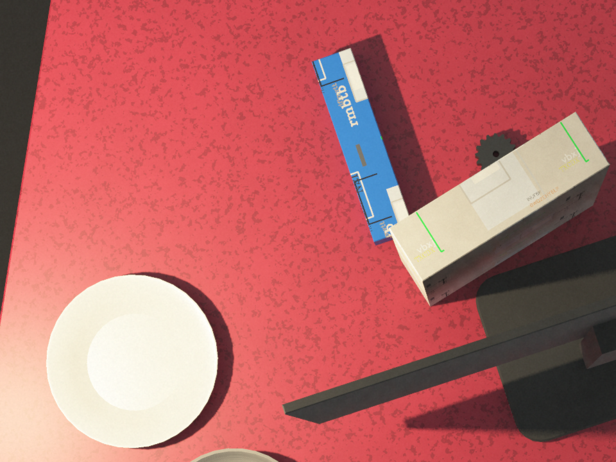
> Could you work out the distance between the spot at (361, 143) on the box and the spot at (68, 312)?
0.33 metres.
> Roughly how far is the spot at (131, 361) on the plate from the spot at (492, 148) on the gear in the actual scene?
0.42 metres.
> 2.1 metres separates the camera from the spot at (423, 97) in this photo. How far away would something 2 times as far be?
4.2 metres.
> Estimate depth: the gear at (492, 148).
2.07 metres.
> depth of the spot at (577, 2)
2.1 metres.
